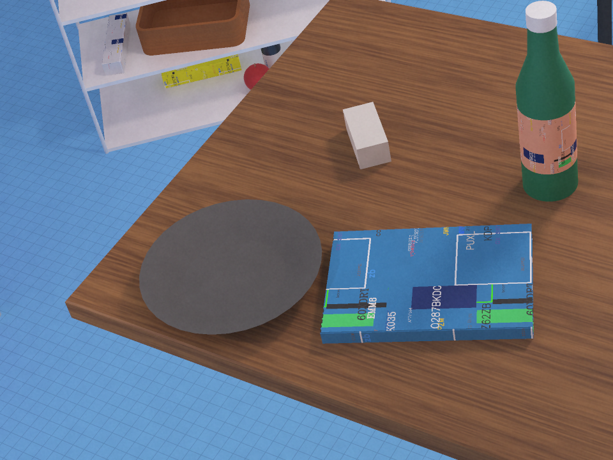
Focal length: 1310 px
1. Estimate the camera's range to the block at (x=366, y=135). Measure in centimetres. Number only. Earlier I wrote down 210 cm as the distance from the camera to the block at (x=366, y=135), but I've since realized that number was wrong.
150
